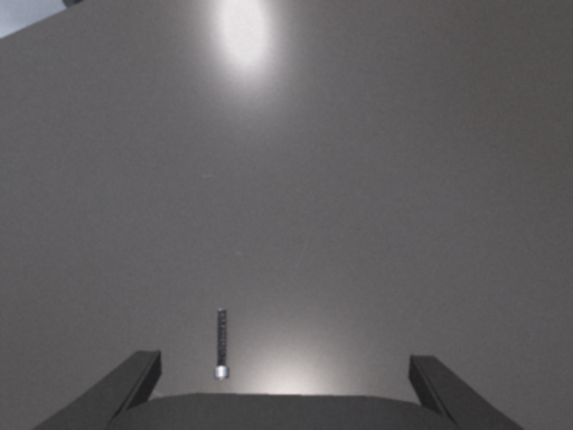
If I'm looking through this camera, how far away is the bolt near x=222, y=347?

It's roughly 15.9 cm from the lens.

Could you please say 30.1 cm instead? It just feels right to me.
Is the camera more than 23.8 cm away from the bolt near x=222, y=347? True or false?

False.

